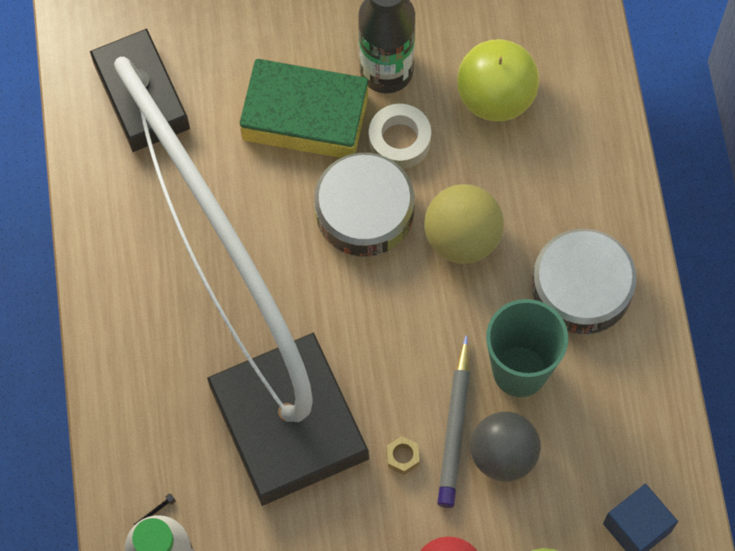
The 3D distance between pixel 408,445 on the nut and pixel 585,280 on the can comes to 0.2 metres.
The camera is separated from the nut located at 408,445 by 1.6 metres.
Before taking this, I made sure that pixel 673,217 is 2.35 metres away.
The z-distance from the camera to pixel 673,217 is 2.35 metres.
